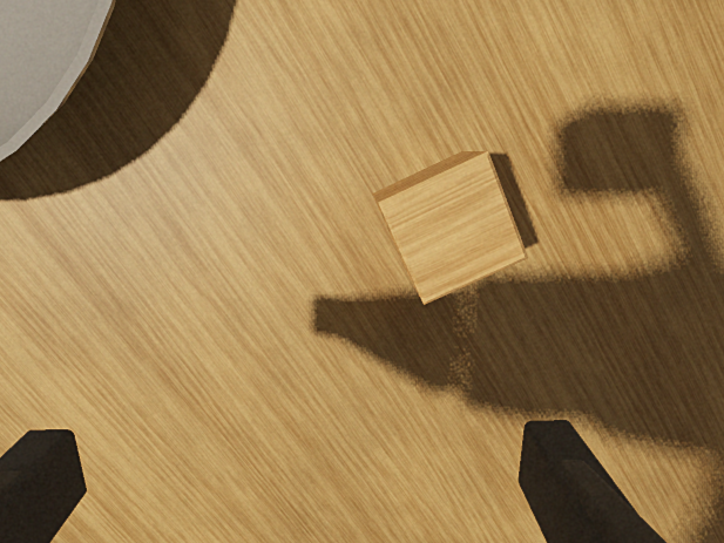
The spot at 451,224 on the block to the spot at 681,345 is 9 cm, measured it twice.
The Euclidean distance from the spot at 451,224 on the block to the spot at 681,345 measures 9 cm.
